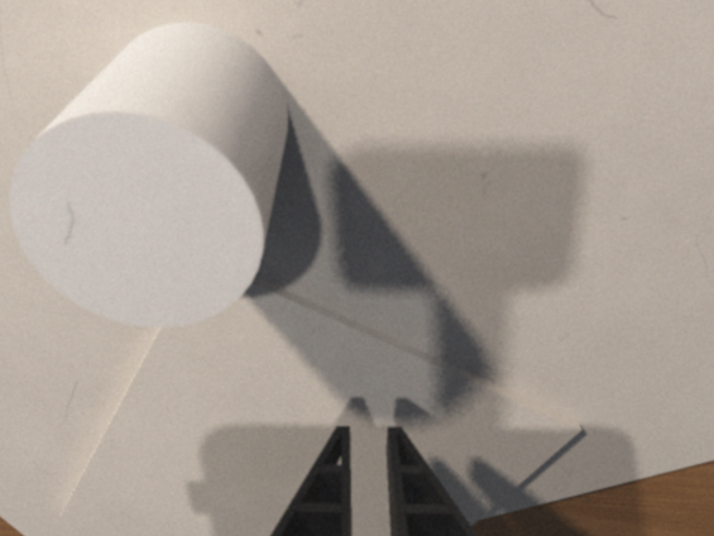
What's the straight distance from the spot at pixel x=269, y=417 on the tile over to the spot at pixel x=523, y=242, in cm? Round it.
7 cm
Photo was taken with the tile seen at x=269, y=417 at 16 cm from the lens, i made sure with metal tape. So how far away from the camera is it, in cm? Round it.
16 cm
